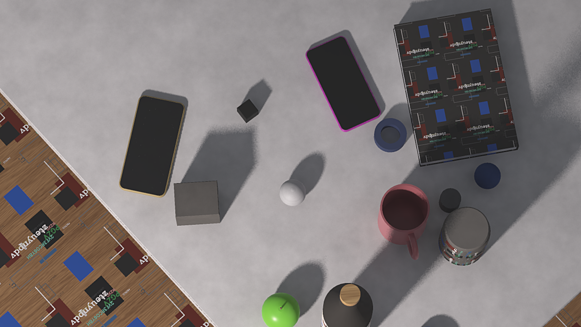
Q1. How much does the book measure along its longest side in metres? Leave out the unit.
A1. 0.24

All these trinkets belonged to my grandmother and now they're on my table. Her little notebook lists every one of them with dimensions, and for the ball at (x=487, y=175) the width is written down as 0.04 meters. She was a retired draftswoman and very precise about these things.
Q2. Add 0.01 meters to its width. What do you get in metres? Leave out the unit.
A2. 0.05

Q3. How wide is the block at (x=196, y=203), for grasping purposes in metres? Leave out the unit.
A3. 0.07

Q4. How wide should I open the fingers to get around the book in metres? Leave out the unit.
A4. 0.16

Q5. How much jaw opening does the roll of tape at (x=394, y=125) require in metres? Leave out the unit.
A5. 0.05

